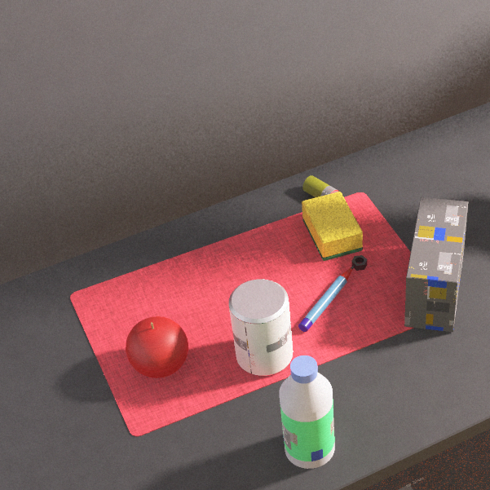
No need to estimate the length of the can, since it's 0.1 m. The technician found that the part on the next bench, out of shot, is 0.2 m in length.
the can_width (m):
0.06
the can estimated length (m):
0.1
